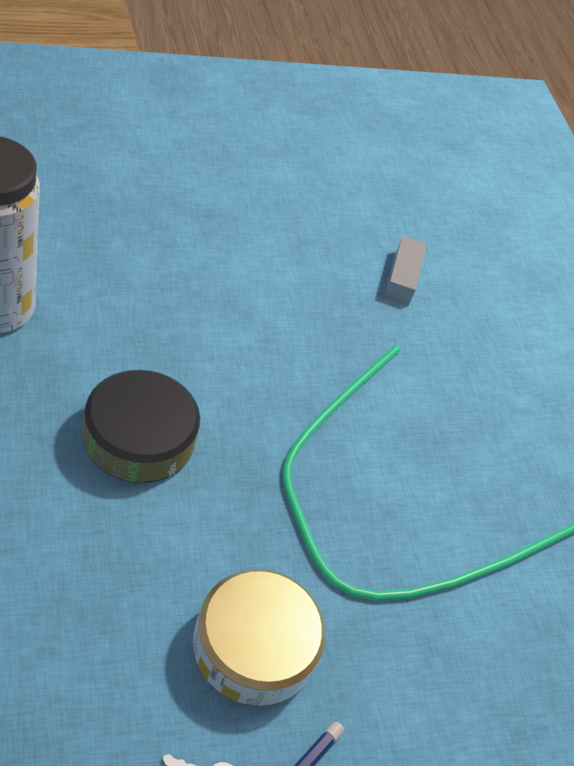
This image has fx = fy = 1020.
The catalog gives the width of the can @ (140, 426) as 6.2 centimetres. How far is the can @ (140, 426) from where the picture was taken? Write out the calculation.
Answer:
Physical size = 6.2 cm (as stated)
Opposite edges: (84, 412), (195, 440)
Apparent size = √((195 − 84)² + (440 − 412)²) = 114 px
Depth = focal length × physical size ÷ apparent size = 1020 × 6.2 ÷ 114 = 55.5 cm
